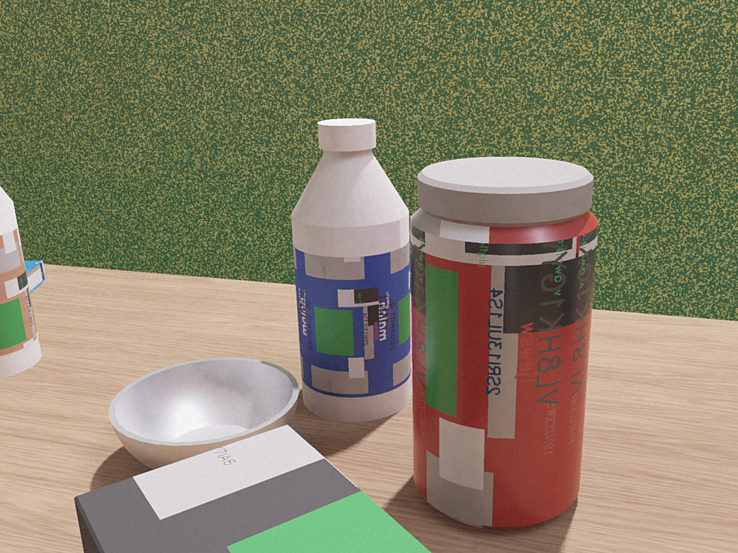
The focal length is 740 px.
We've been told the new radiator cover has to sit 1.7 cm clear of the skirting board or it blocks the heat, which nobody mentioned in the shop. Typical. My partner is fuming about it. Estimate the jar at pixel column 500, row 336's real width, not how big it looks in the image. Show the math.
Distance ≈ 30.7 cm
Edge pixels: (412, 343), (589, 343)
Apparent span = 589 - 412 = 177 px
True span = distance · apparent span / focal length = 30.7 · 177 / 740 = 7.3 cm
